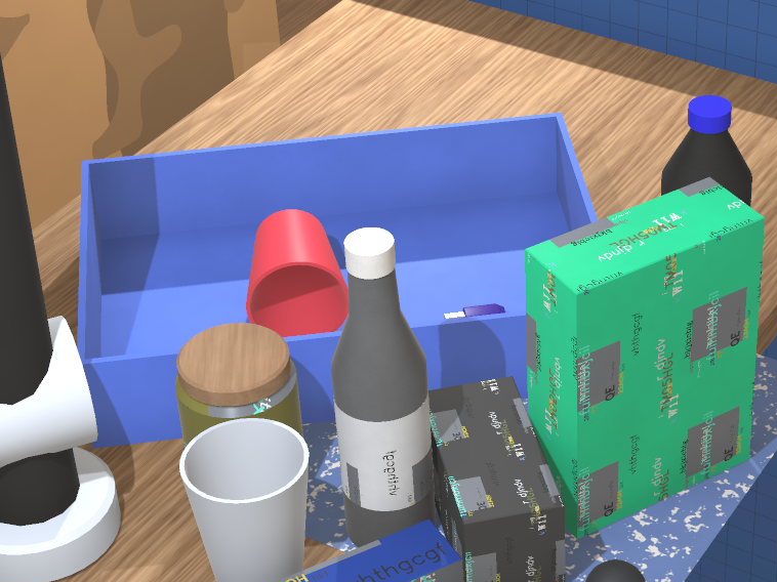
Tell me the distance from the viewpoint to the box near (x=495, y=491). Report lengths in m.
The distance from the camera to the box near (x=495, y=491) is 1.27 metres.
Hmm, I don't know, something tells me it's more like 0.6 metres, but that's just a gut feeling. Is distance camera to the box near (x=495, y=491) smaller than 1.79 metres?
yes
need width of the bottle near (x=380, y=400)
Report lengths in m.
The width of the bottle near (x=380, y=400) is 0.06 metres.
